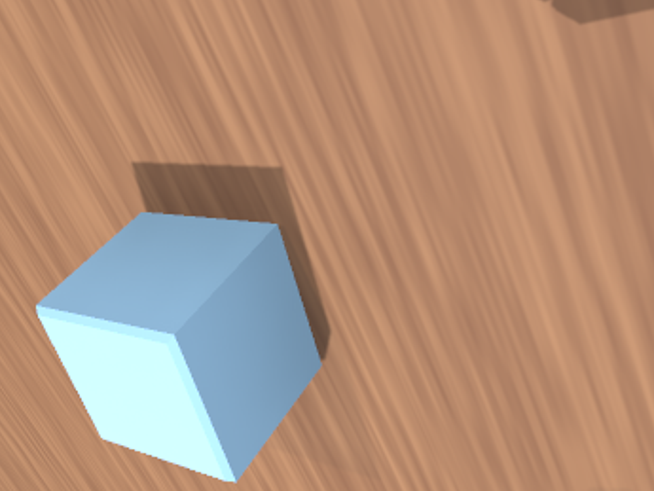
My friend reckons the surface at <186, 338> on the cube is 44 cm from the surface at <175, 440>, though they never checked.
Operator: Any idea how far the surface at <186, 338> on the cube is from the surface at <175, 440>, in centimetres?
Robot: 3 centimeters.
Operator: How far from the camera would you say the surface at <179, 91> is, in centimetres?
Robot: 16.6 centimeters.
